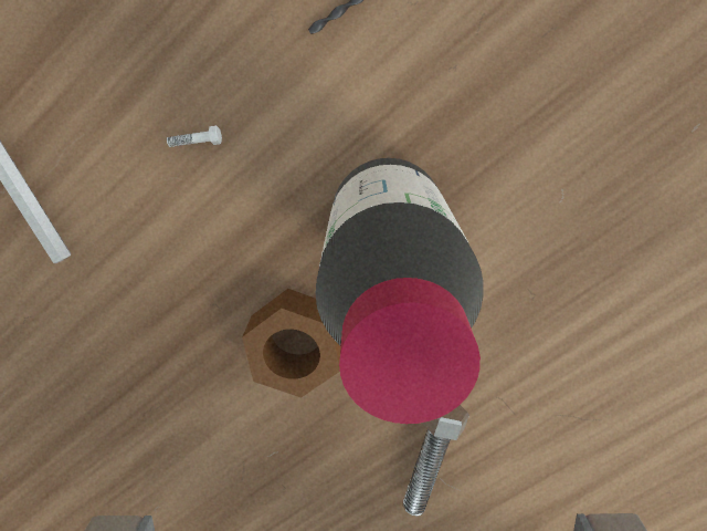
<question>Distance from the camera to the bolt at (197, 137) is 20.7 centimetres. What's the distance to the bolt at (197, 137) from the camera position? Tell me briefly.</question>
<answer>No need to estimate: it's 20.7 centimetres.</answer>
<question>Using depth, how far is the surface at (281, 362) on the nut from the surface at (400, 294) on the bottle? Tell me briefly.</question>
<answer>It comes to 14 centimetres.</answer>
